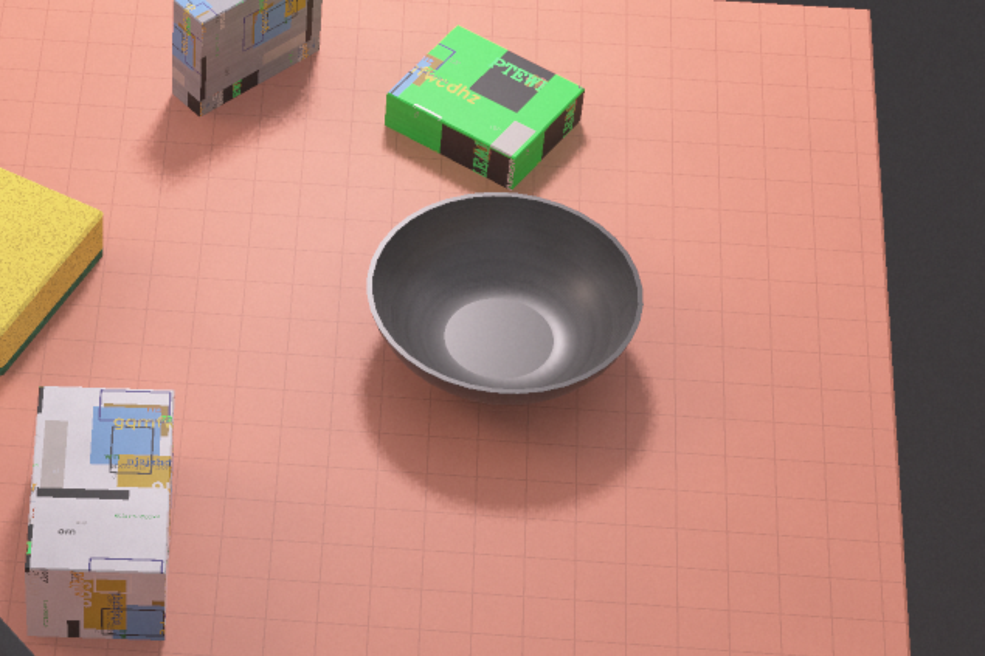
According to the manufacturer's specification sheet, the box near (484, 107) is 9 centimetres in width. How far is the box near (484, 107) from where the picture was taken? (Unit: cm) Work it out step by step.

Actual span = 9.0 cm, as given
Edge pixels: (413, 70), (556, 144)
Span in the image = √((556 − 413)² + (144 − 70)²) = 161 px
Focal length ≈ 3510 px
Depth = focal length × actual span ÷ span in the image = 3510 × 9.0 ÷ 161 = 196.2 cm
